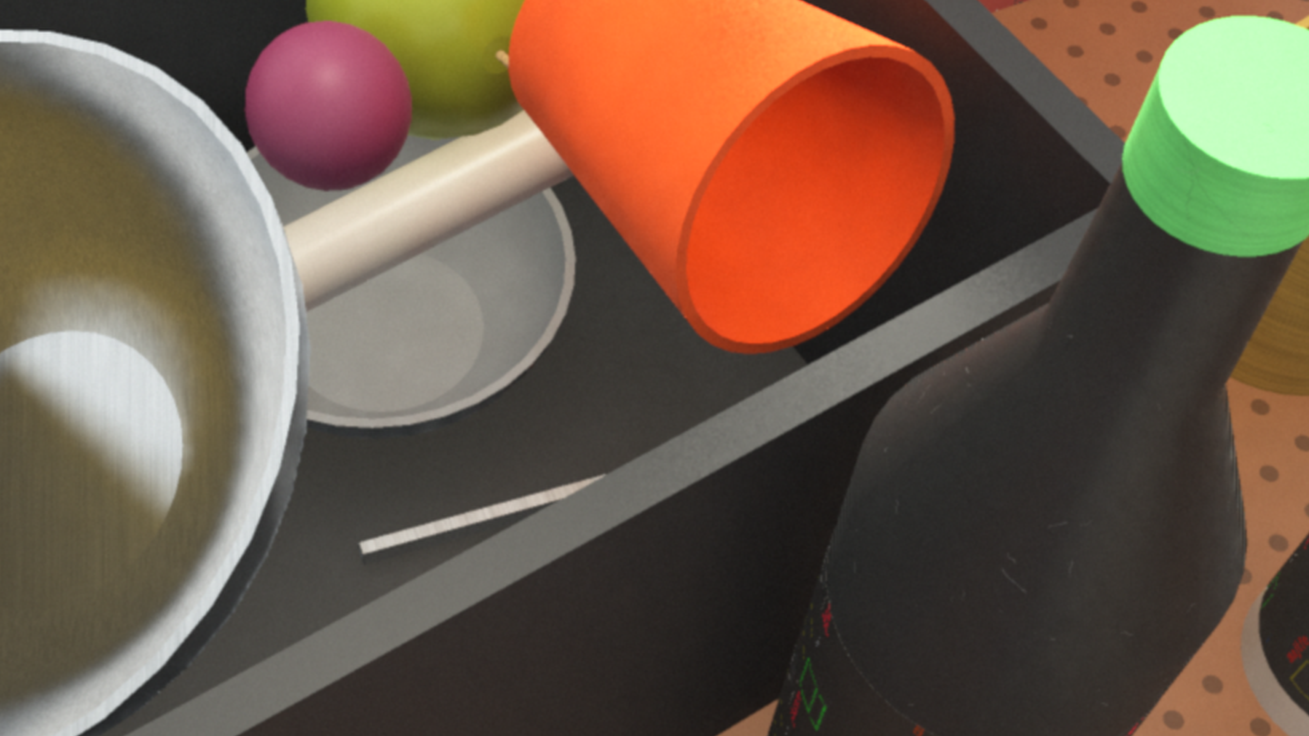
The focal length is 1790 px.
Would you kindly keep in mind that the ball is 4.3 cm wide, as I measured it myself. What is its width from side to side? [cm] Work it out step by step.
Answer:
True span ~ 4.3 cm (given)
There's nothing to calculate: the width is 4.3 cm.
